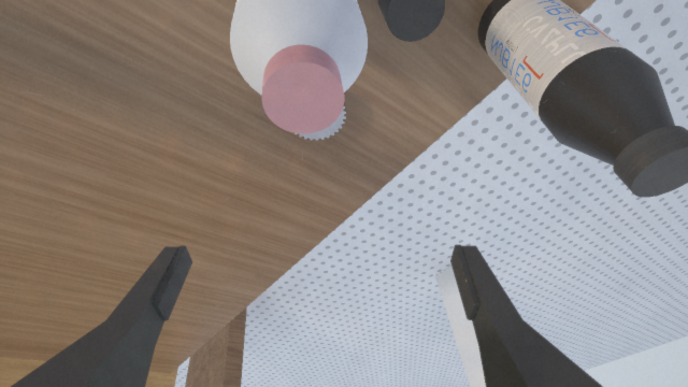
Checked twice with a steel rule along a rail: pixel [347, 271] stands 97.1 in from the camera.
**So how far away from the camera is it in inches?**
97.1 in.

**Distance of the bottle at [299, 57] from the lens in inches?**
6.7 in.

